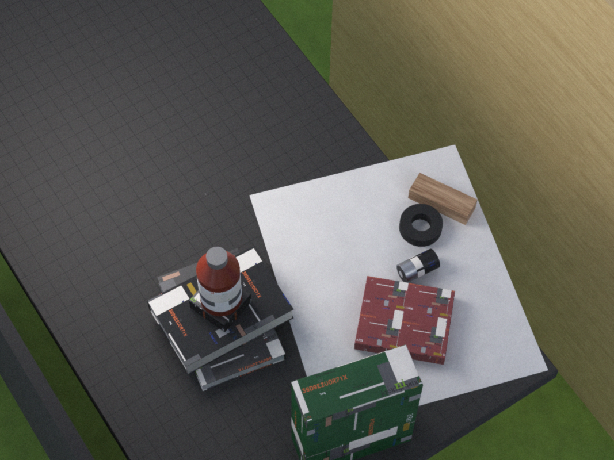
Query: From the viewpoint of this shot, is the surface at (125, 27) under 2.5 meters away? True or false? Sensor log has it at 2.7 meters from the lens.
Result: False
